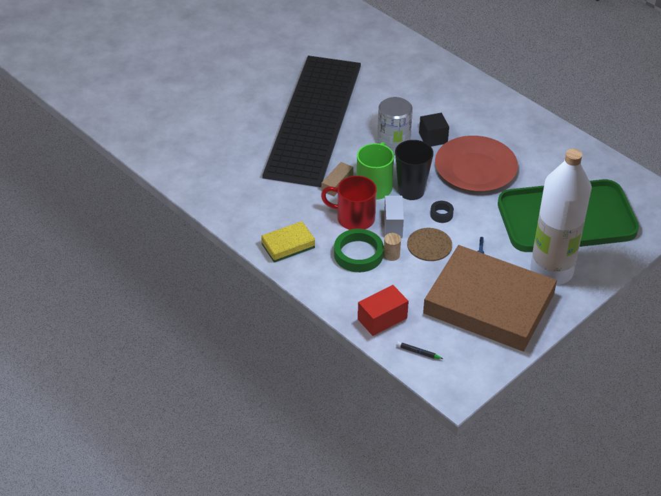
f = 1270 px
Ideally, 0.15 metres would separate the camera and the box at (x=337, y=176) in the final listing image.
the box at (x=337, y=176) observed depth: 2.72 metres
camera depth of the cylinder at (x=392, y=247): 2.55 metres
